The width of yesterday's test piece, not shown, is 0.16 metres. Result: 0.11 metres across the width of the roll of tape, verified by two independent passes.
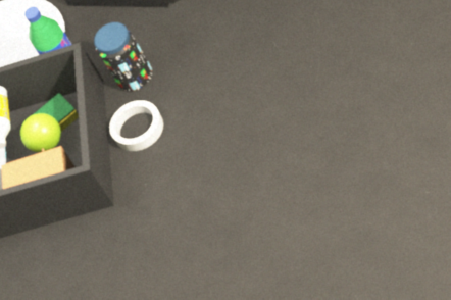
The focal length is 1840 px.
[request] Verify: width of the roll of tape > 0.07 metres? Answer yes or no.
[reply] Yes.
